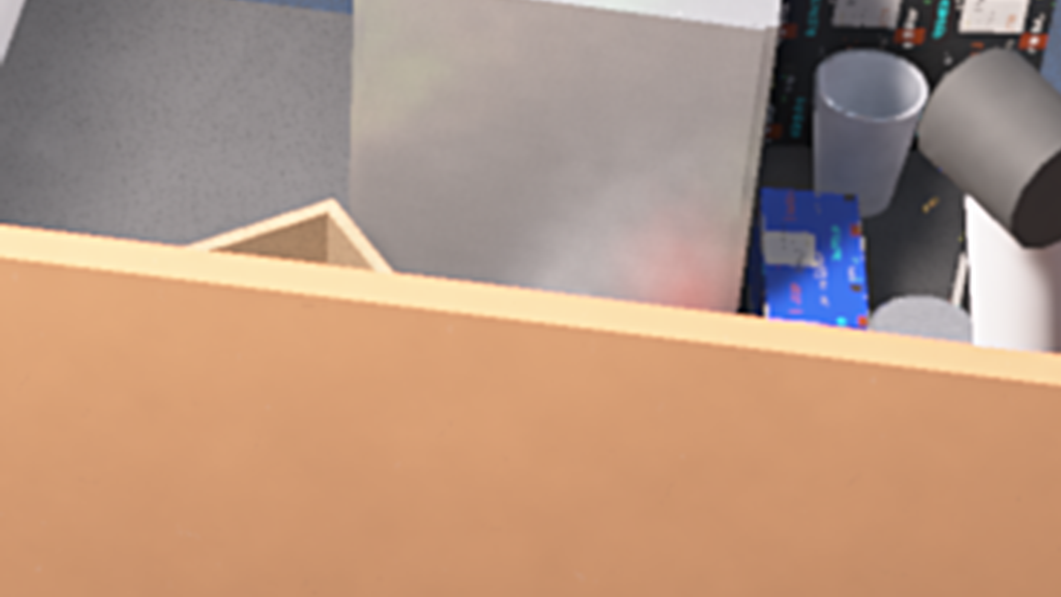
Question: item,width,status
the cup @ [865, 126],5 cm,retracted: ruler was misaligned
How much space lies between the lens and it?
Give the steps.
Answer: True size ≈ 6.5 cm
Endpoints: (815, 115), (906, 145)
Size in the image = √((906 − 815)² + (145 − 115)²) = 96 px
Focal length ≈ 3150 px
Distance = focal length × true size ÷ size in the image = 3150 × 6.5 ÷ 96 = 213.3 cm
